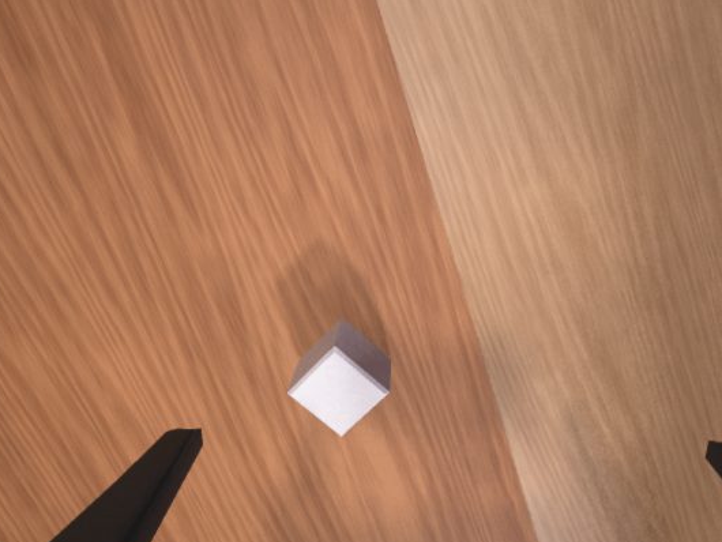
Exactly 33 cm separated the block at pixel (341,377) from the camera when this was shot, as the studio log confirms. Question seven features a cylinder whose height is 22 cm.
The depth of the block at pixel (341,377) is 33 cm.
